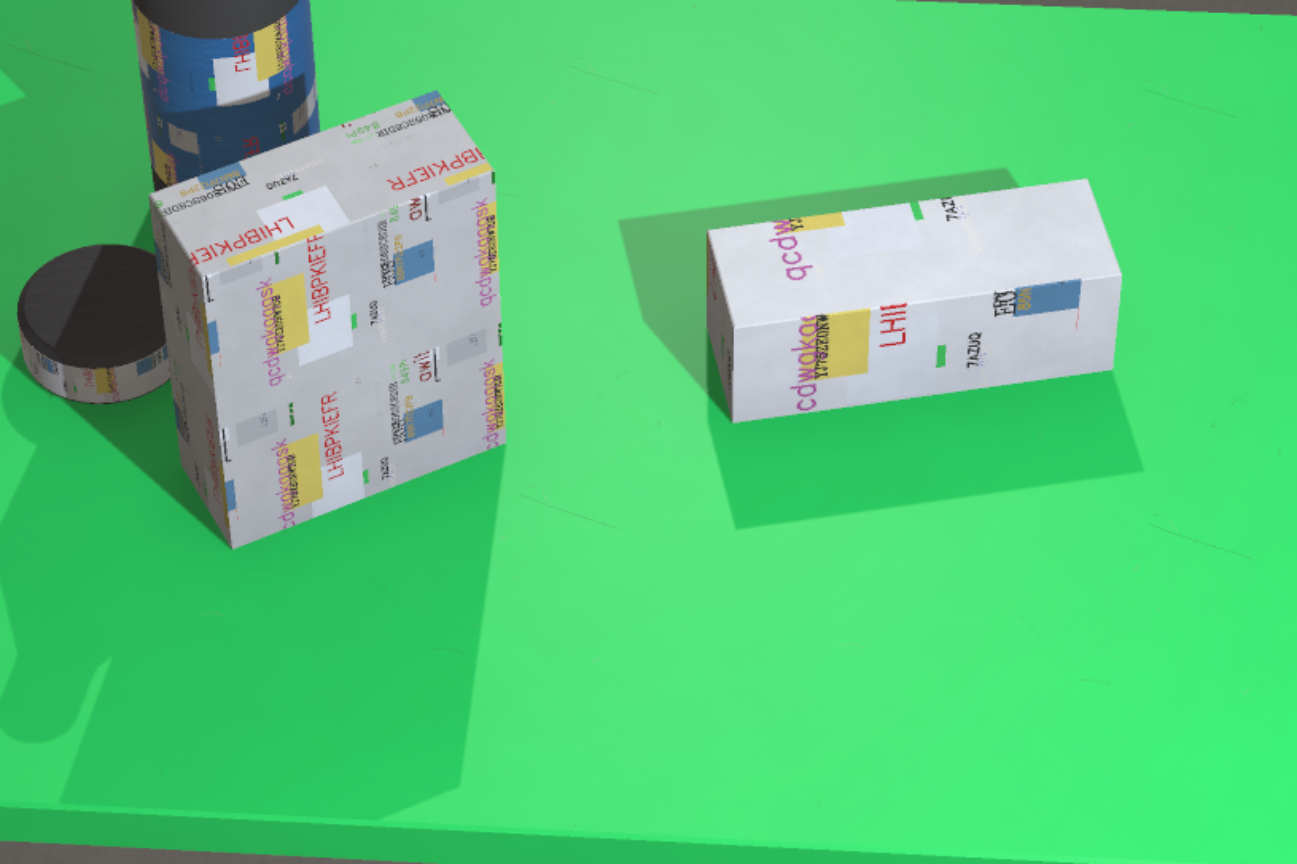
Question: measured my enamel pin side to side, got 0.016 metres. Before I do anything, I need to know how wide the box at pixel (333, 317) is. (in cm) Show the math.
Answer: Depth ≈ 213.3 cm
Endpoints: (171, 378), (497, 260)
Span in pixels = √((497 − 171)² + (378 − 260)²) = 347 px
Focal length ≈ 4510 px
True span = depth × span in pixels ÷ focal length = 213.3 × 347 ÷ 4510 = 16.4 cm
